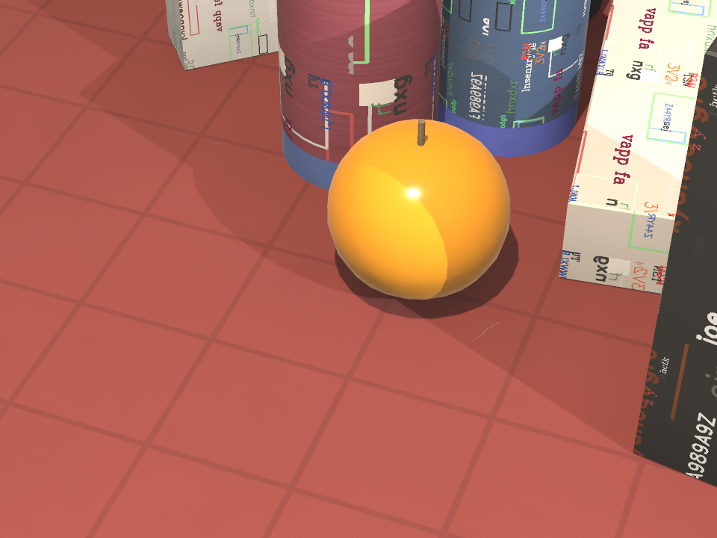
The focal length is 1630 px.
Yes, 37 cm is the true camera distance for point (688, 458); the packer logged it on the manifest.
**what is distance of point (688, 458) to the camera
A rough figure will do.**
37 cm

